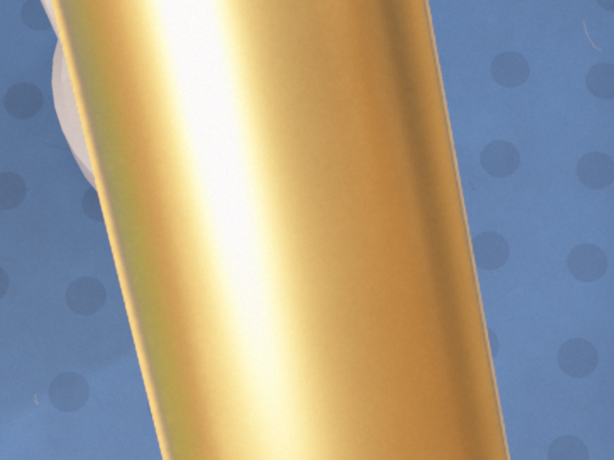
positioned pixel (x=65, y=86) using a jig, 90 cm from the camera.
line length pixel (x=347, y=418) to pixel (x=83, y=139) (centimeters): 49.2
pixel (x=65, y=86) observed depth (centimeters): 90
